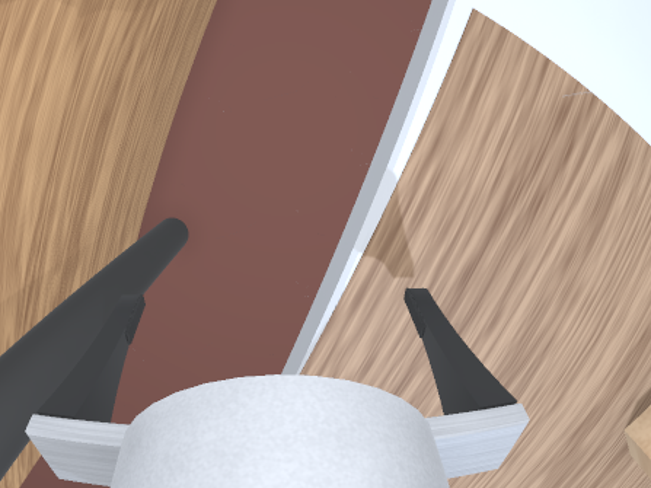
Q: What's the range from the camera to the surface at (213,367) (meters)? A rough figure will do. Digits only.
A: 1.2
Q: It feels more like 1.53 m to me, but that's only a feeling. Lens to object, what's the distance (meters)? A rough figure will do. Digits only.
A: 1.2
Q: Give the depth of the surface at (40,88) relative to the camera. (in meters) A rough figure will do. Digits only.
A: 0.38
